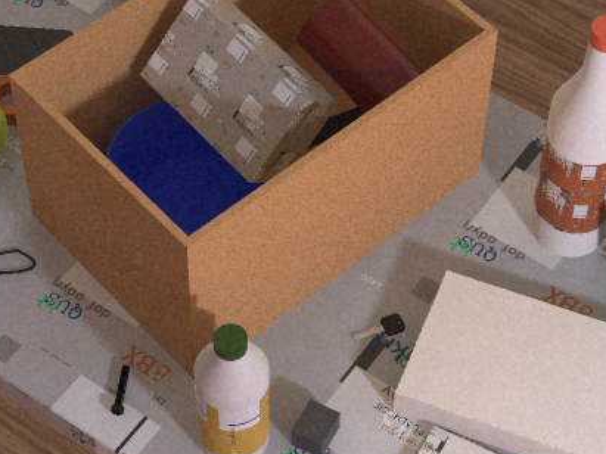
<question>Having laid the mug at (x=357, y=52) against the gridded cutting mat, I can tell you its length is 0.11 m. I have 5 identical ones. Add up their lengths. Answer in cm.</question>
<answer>55 cm</answer>
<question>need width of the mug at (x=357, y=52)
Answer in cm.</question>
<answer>7 cm</answer>
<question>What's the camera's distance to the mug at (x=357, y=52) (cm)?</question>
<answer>183 cm</answer>
